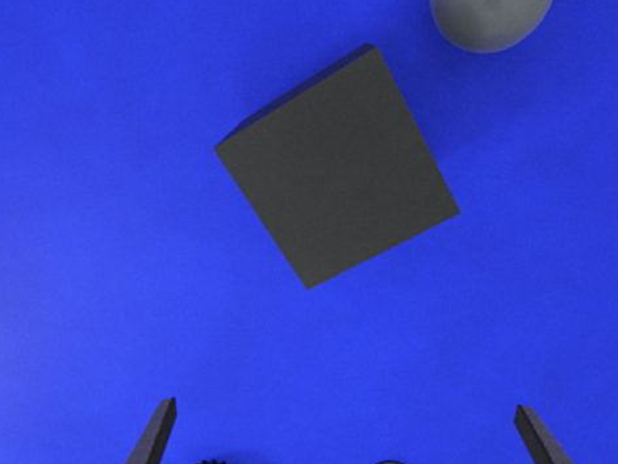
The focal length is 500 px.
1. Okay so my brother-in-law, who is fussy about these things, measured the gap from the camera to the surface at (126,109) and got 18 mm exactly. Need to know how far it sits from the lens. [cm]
I think there's been a mix-up: it looks like 18.4 centimeters, not 18 mm.
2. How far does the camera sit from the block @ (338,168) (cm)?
approximately 13.7 centimeters
